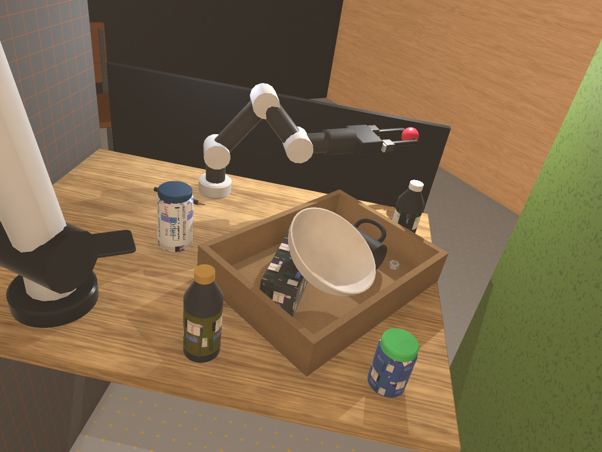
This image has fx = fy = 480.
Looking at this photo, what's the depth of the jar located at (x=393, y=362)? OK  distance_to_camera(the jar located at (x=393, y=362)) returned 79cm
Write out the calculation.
Depth ≈ 79.0 cm (your figure)
Answer: 79.0 cm
